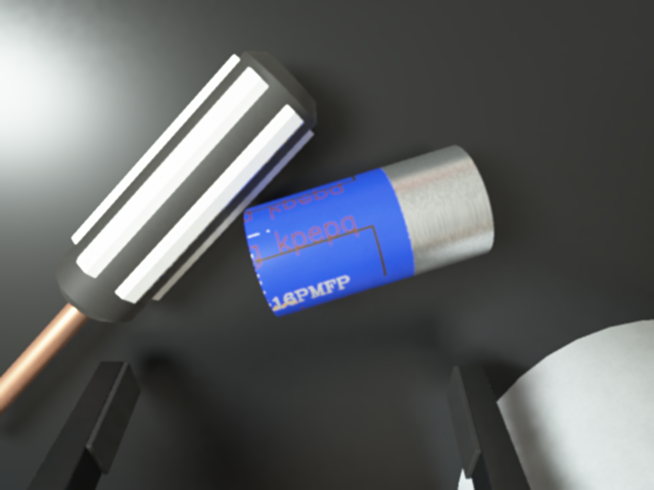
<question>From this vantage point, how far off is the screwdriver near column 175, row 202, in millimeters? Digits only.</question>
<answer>92</answer>
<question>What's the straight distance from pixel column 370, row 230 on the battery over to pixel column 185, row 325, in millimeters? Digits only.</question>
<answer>60</answer>
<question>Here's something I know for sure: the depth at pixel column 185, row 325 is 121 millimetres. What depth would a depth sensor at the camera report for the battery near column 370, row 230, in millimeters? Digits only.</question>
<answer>92</answer>
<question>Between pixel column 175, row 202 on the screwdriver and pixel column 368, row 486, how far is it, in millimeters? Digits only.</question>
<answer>102</answer>
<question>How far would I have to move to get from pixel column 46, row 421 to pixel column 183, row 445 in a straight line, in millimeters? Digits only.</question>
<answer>38</answer>
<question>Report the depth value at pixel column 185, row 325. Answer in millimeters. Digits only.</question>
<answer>121</answer>
